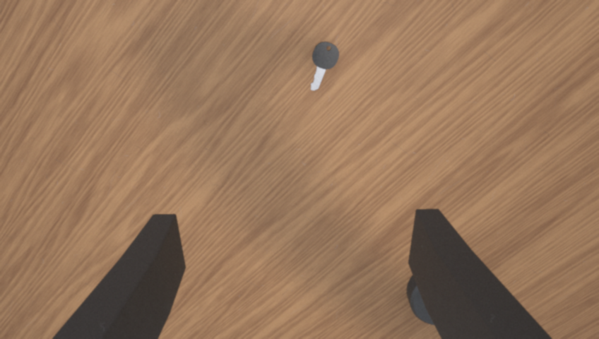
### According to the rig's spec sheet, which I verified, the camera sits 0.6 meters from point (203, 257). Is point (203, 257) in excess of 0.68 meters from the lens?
Nope.

